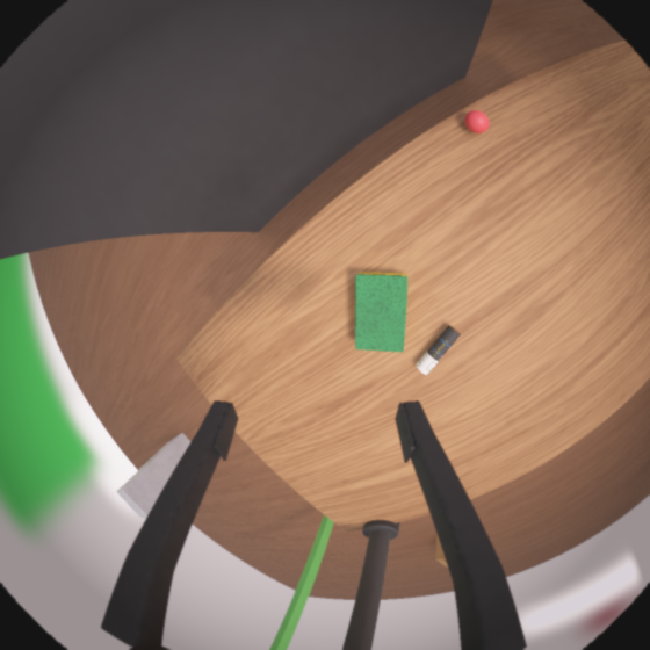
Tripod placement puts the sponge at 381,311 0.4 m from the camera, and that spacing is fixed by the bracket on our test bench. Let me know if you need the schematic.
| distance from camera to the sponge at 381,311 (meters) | 0.4 |
